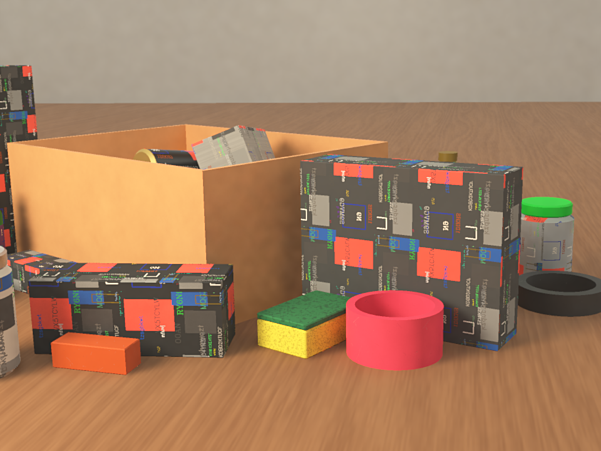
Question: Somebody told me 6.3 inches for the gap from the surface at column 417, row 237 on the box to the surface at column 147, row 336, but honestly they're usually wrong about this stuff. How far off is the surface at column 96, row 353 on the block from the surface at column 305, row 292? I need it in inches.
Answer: 9.6 inches

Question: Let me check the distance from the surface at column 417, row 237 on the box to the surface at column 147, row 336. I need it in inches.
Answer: 11 inches

